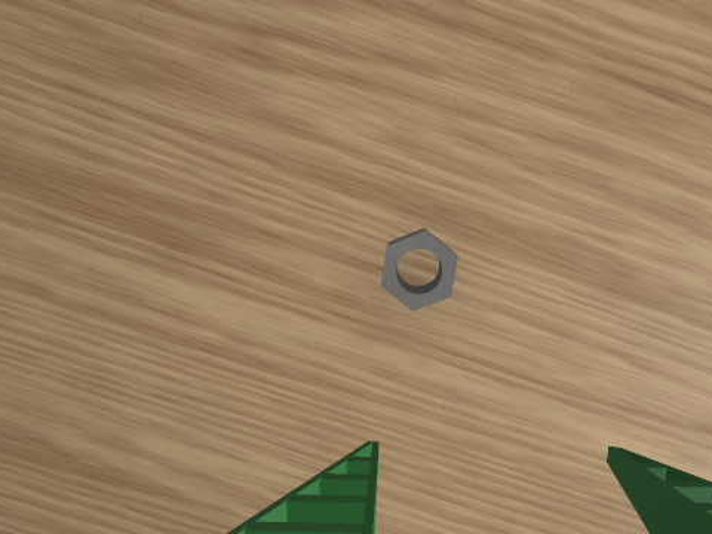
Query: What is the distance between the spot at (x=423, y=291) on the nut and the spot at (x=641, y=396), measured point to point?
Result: 153mm
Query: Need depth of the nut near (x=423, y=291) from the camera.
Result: 207mm
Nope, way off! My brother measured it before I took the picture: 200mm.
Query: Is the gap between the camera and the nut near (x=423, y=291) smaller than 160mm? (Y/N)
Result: N
